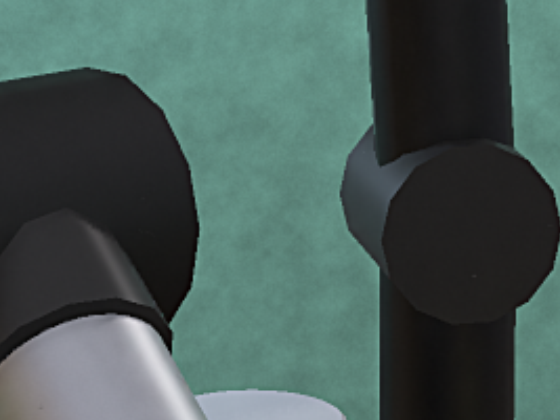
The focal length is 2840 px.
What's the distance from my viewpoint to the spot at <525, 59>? 371.7 centimetres.
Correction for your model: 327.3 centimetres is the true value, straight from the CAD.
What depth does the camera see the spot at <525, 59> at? 327.3 centimetres.
